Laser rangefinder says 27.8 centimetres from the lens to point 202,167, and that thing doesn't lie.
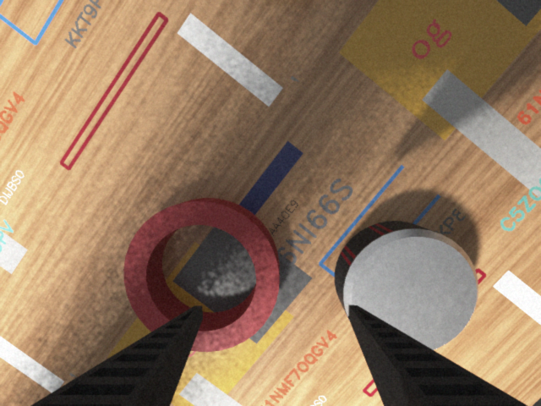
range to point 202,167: 27.8 centimetres
